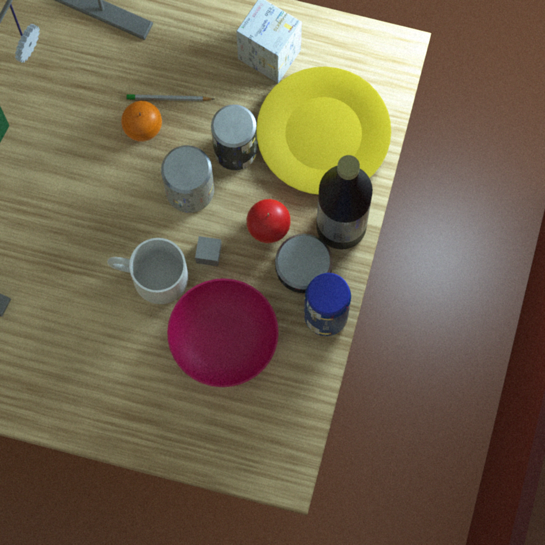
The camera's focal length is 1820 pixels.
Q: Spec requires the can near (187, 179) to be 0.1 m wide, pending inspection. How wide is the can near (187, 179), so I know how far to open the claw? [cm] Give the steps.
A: Distance ≈ 264.6 cm
Edge pixels: (163, 182), (212, 175)
Span in the image = √((212 - 163)² + (182 - 175)²) = 49 px
Real span = distance · span in the image / focal length = 264.6 · 49 / 1820 = 7.1 cm
